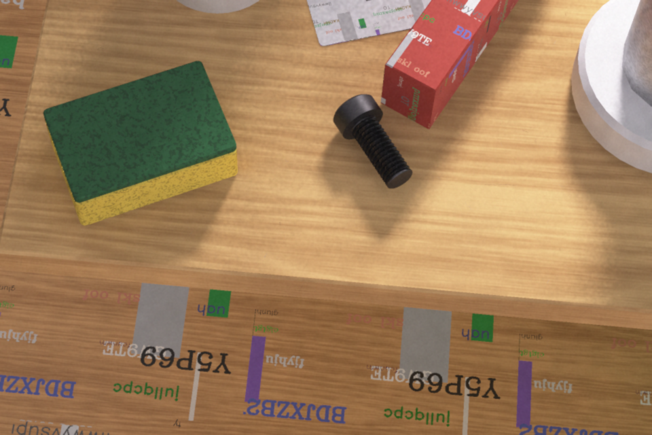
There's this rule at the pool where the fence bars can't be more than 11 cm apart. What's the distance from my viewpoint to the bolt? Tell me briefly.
102 cm from the camera.

